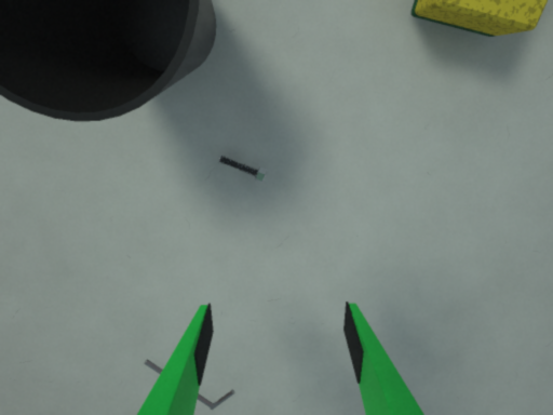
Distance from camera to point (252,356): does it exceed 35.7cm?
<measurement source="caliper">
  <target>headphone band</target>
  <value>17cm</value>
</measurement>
no
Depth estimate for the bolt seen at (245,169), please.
23.3cm
